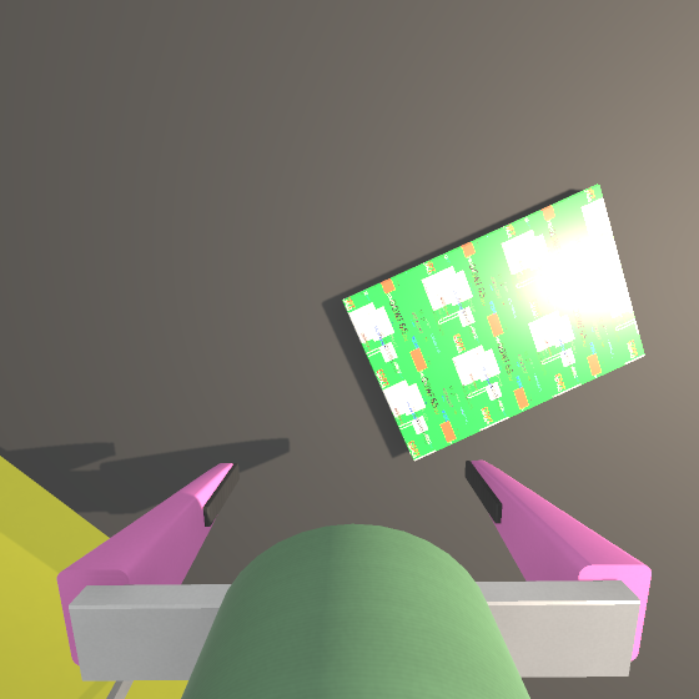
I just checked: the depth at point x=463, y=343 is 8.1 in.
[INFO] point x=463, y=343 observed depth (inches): 8.1
